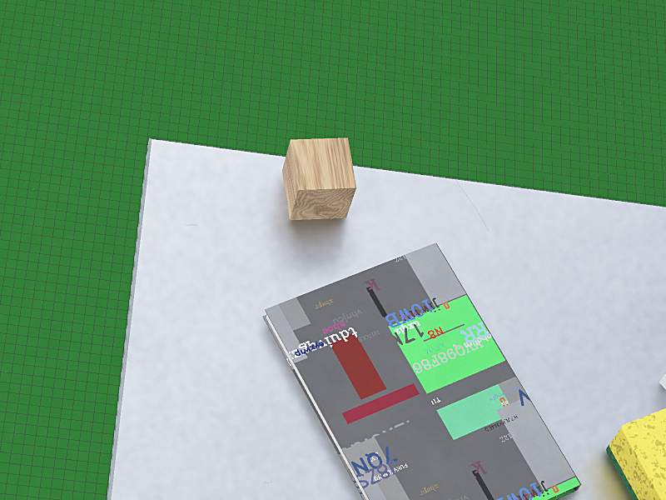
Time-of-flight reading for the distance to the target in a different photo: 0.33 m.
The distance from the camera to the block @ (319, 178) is 1.29 m.
